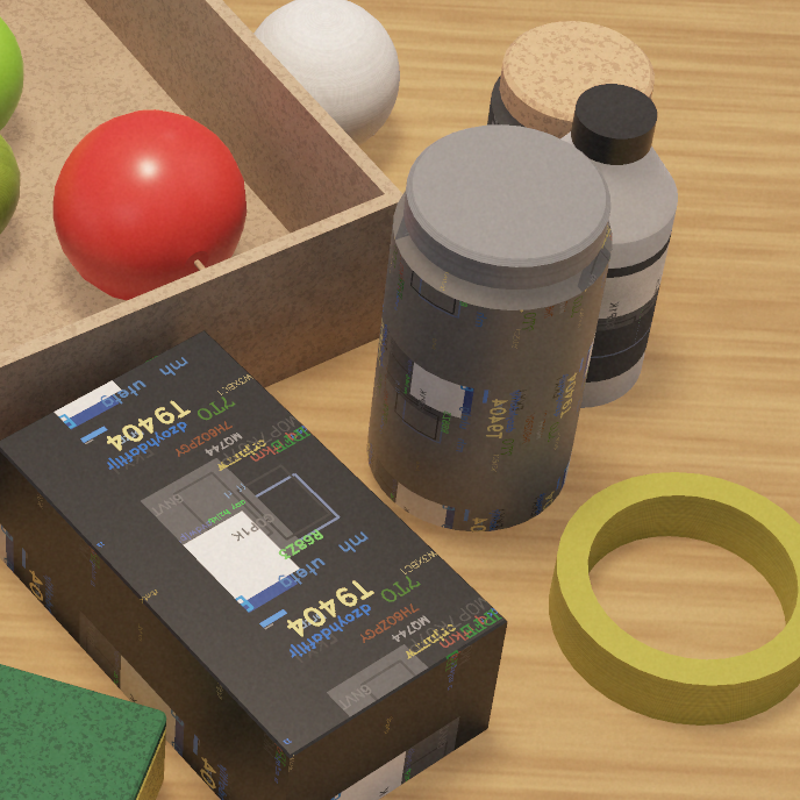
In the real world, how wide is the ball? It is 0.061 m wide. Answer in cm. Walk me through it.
Actual size = 6.1 cm (your figure)
Answer: 6.1 cm
